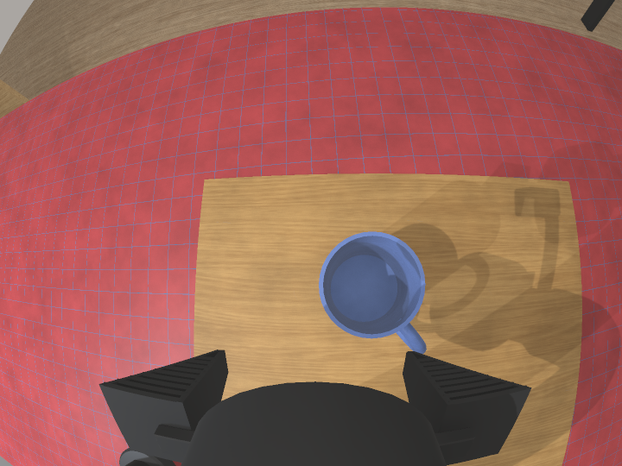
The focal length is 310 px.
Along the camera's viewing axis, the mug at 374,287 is 307 mm out.
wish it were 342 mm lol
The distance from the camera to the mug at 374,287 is 307 mm.
